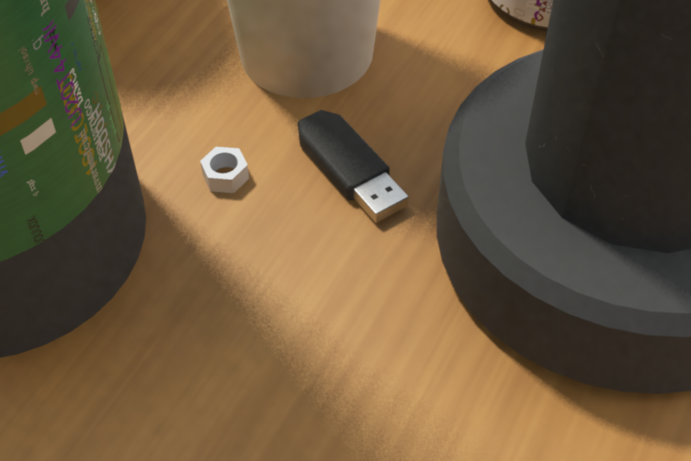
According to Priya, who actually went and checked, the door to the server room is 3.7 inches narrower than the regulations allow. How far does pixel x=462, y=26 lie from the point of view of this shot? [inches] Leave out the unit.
14.1

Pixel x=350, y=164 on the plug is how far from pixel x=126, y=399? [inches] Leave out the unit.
3.8

